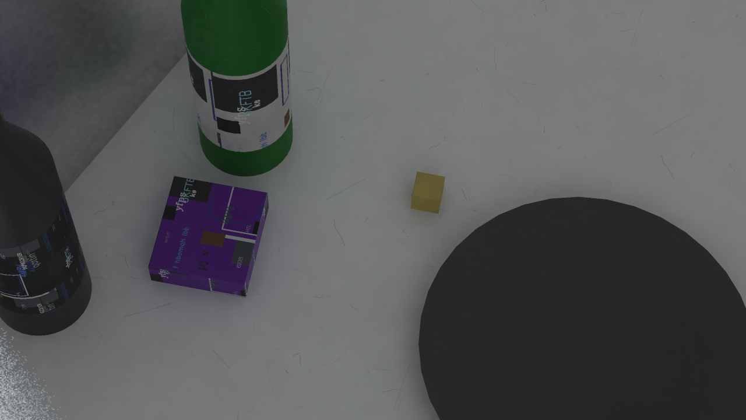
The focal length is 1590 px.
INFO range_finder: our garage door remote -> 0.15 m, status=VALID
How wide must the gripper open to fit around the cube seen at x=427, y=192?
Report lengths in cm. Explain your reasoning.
Depth: about 125.9 cm
Edge pixels: (413, 189), (442, 195)
Span in pixels = sqrt((442 - 413)^2 + (195 - 189)^2) = 30 px
True span = depth * span in pixels / focal length = 125.9 * 30 / 1590 = 2.4 cm
